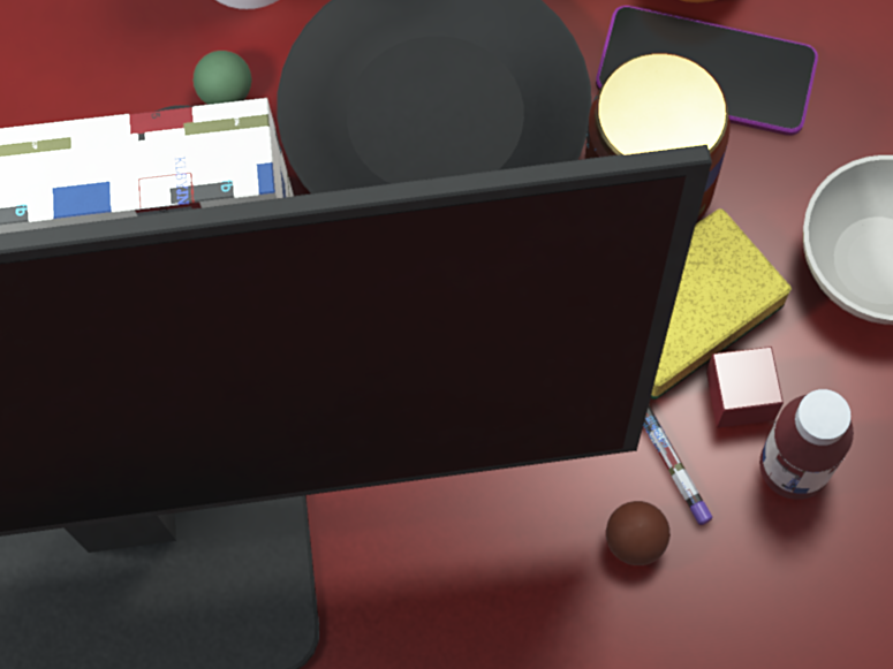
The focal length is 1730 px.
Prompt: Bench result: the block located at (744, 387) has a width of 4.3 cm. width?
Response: 4.3 cm

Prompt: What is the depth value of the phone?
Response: 119.3 cm

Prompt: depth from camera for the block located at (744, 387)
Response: 107.3 cm

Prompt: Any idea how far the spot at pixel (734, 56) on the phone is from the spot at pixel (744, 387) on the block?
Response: 25.2 cm

